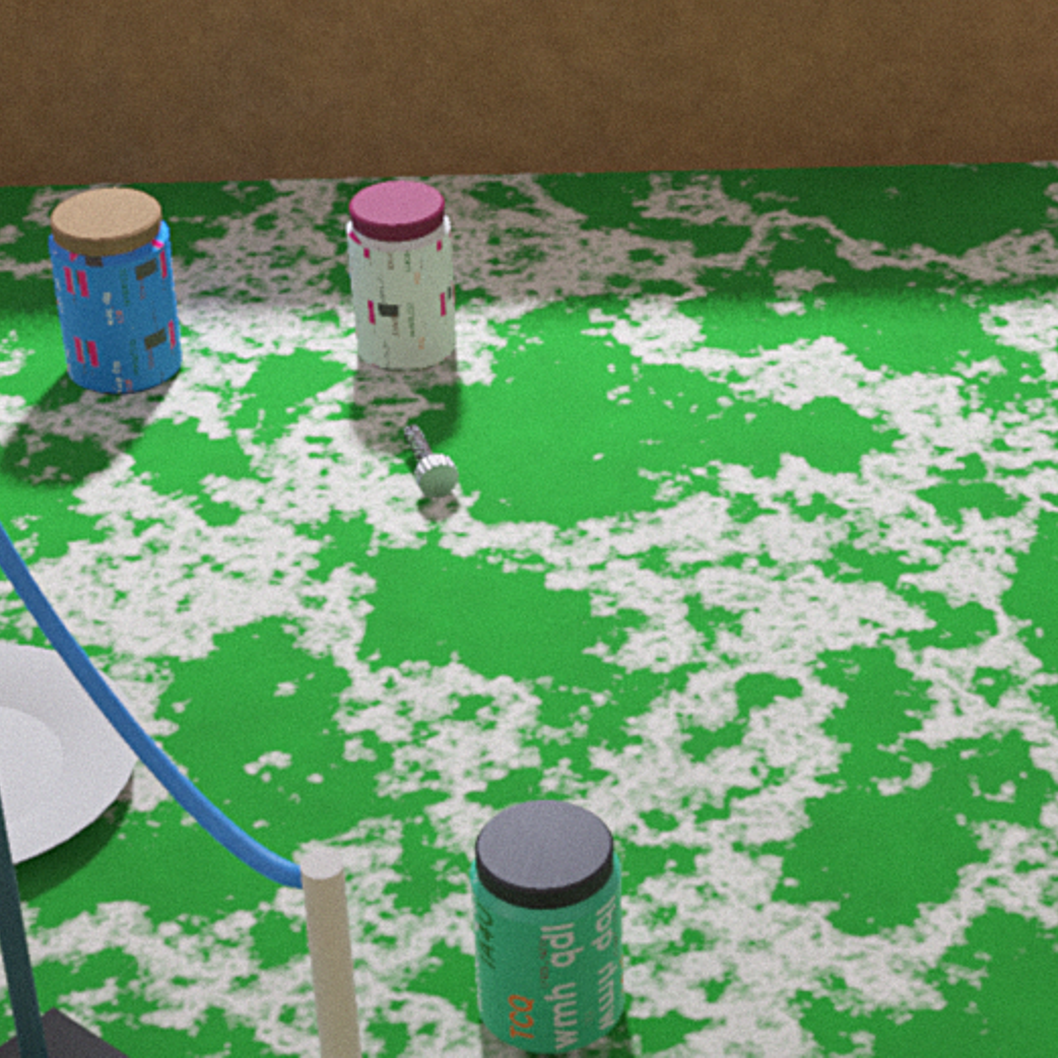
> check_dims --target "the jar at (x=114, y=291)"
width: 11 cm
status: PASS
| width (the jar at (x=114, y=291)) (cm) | 11 |
